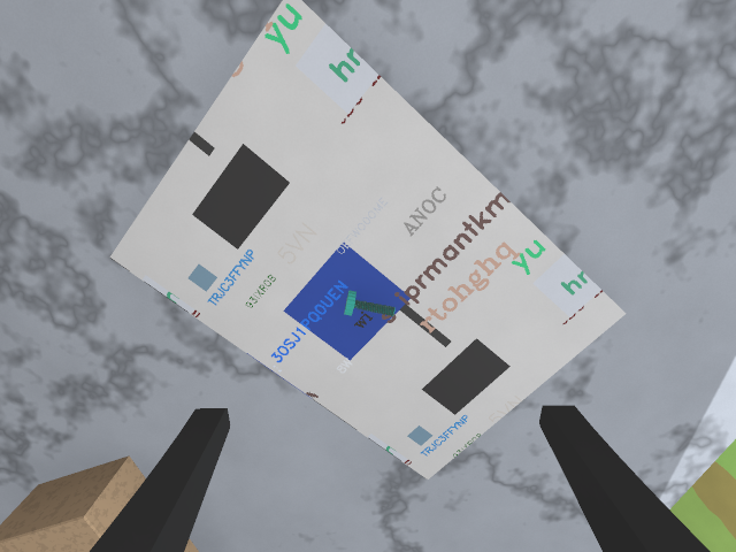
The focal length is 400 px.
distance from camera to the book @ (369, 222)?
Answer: about 19 centimetres
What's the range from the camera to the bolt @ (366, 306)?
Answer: about 19 centimetres
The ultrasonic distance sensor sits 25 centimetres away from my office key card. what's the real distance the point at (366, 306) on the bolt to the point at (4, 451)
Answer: about 25 centimetres
